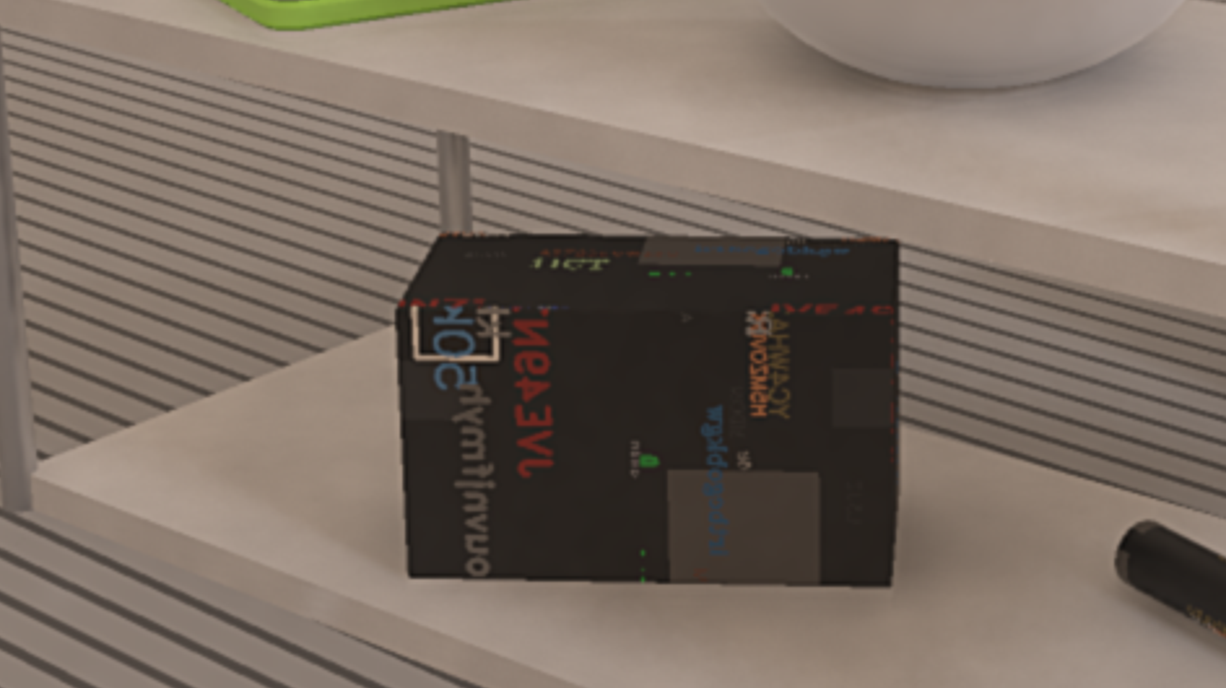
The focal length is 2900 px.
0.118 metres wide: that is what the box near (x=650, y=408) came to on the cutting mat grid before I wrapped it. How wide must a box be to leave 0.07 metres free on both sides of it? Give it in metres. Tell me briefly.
That comes to 0.258 metres.
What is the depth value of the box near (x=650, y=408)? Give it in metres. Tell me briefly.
The box near (x=650, y=408) is at a depth of 0.683 metres.
